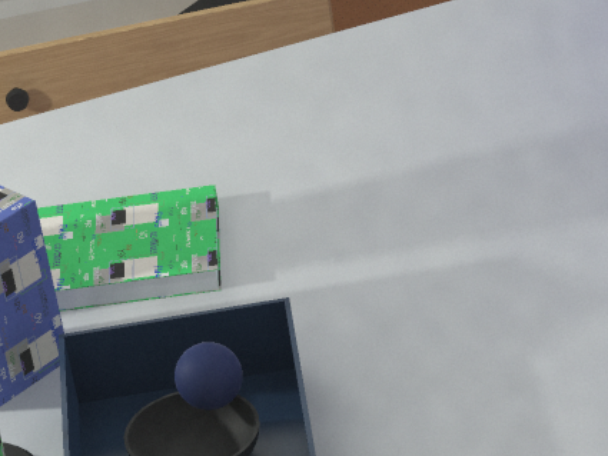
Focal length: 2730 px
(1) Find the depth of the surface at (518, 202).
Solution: 8.4 ft
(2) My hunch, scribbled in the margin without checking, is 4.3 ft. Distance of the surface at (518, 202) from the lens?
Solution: 8.4 ft
